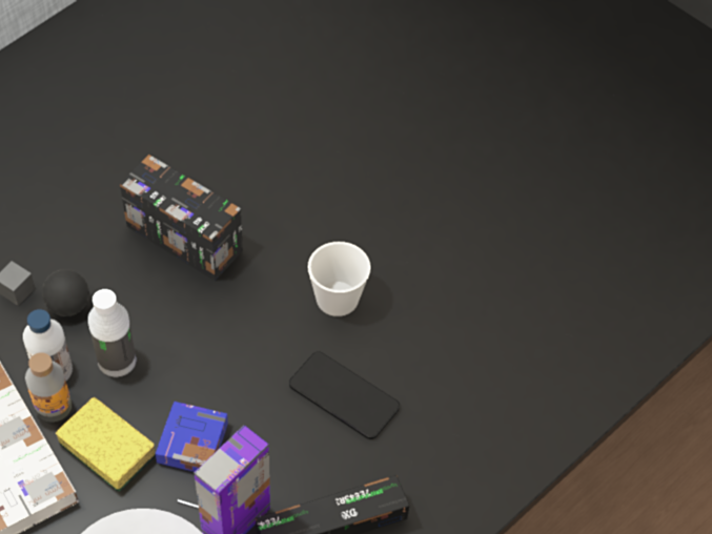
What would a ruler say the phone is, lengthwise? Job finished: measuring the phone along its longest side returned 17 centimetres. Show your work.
Actual span = 17.0 cm (as stated)
No estimate is needed, so the answer is 17.0 cm.
